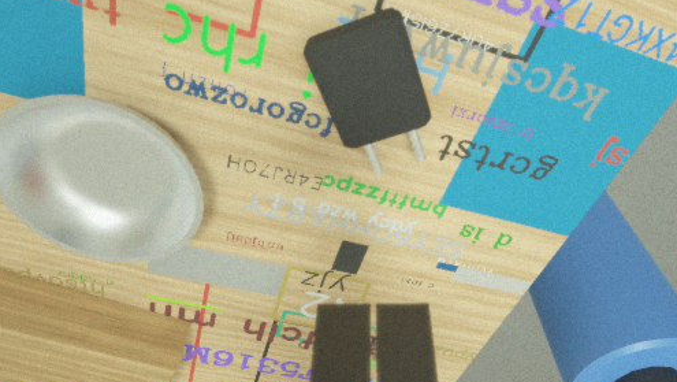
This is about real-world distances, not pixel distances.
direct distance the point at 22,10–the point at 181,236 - 0.099 metres
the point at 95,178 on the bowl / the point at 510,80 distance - 0.18 metres
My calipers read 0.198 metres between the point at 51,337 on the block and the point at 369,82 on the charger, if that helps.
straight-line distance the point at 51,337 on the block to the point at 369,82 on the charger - 0.198 metres
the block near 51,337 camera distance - 0.242 metres
